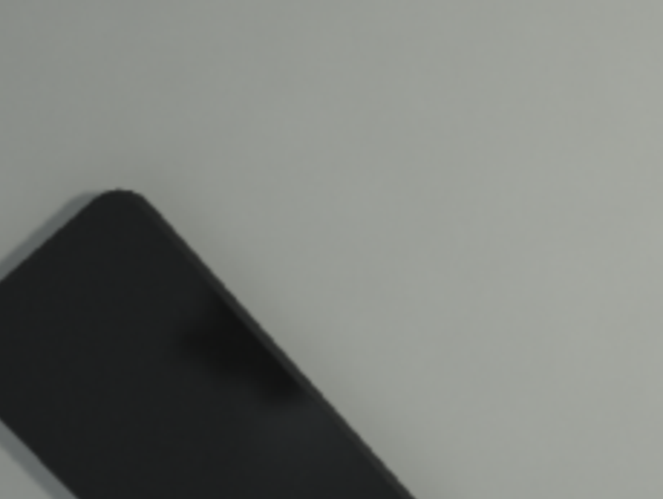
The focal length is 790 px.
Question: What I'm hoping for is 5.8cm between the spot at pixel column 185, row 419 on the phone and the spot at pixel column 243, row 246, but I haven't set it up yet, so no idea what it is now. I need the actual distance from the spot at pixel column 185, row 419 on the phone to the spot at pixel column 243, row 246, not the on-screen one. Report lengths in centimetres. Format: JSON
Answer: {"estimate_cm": 5}

